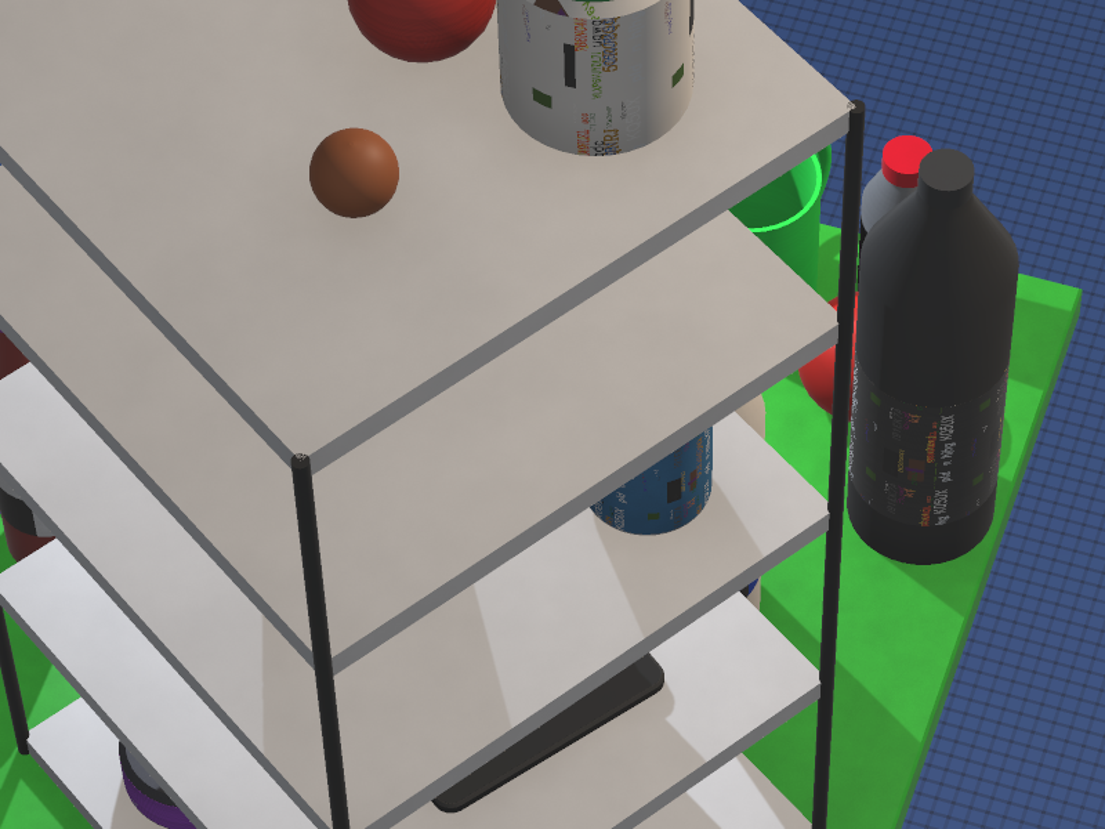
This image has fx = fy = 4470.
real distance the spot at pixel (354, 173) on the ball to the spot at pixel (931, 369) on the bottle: 0.62 metres
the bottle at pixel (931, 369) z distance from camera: 2.49 metres
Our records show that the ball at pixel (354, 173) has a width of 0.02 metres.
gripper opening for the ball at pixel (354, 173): 0.02 metres
